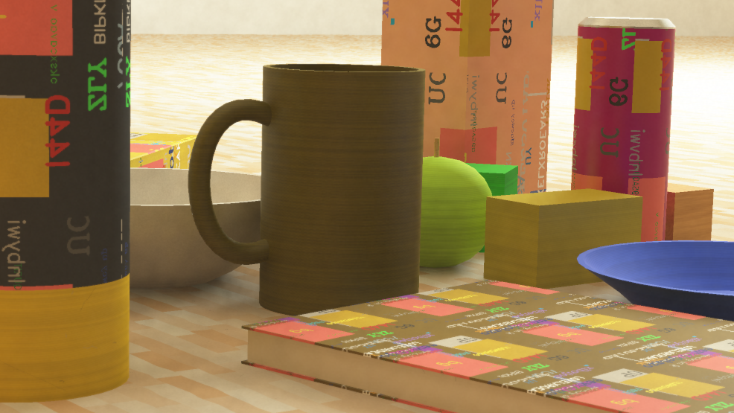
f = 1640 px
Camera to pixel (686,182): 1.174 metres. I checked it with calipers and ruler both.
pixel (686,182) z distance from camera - 1.174 metres.
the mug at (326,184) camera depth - 0.651 metres.
